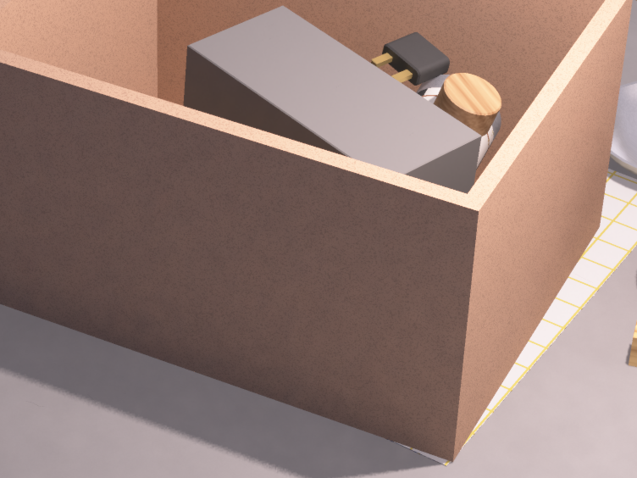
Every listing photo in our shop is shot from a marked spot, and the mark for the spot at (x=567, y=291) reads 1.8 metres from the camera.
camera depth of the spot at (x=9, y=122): 1.65 metres.
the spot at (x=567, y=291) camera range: 1.8 metres.
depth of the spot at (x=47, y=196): 1.67 metres.
